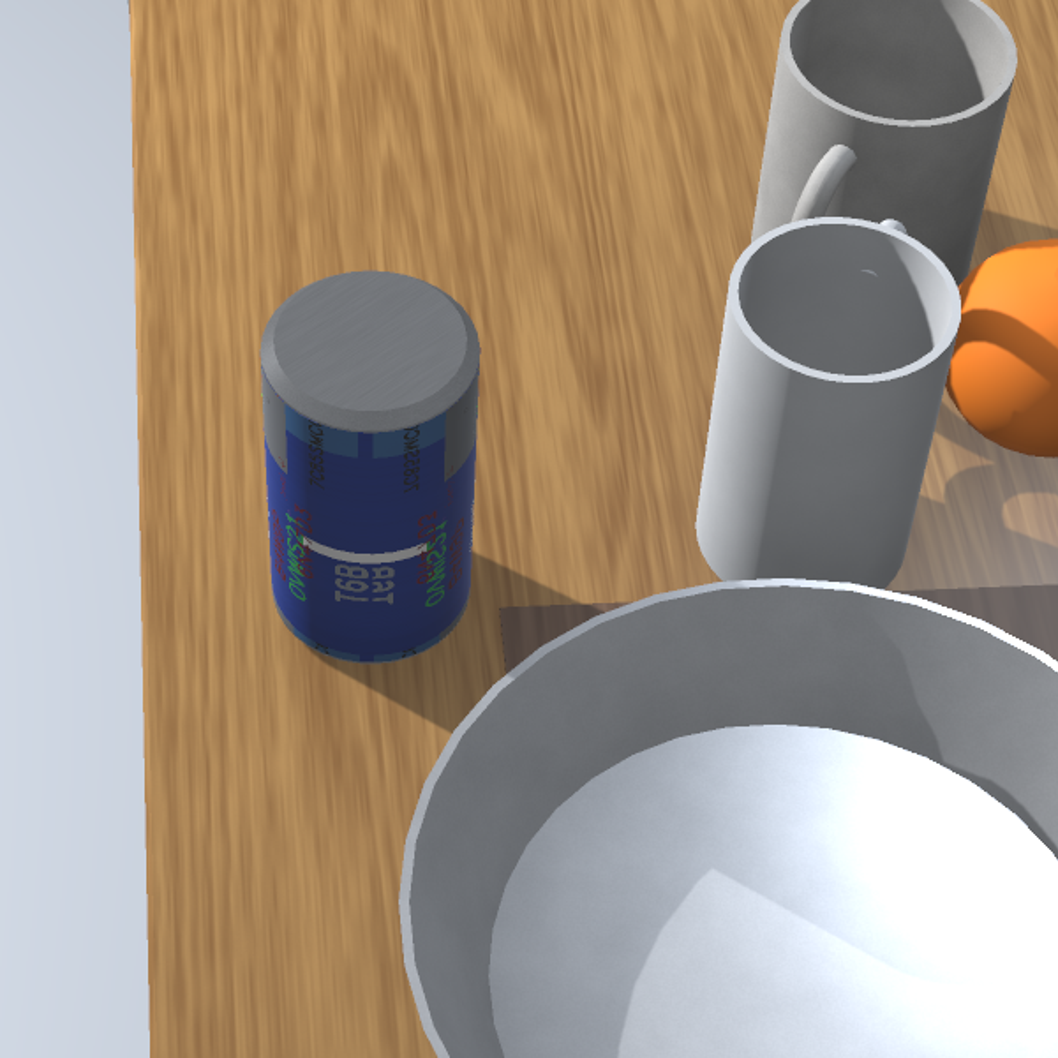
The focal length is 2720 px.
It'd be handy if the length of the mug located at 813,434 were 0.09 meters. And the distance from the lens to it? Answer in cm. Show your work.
Actual size ≈ 11.7 cm
Opposite edges: (805, 580), (856, 220)
Size in pixels = sqrt((856 - 805)^2 + (580 - 220)^2) = 364 px
Distance = focal length * actual size / size in pixels = 2720 * 11.7 / 364 = 87.4 cm
